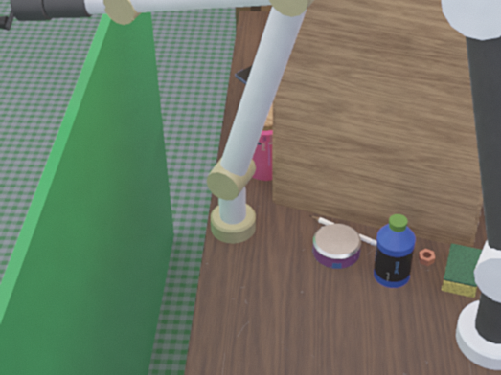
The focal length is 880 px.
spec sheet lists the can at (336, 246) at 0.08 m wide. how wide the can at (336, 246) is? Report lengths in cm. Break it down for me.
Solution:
Physical size = 8.0 cm (given)
So the width is 8.0 cm.
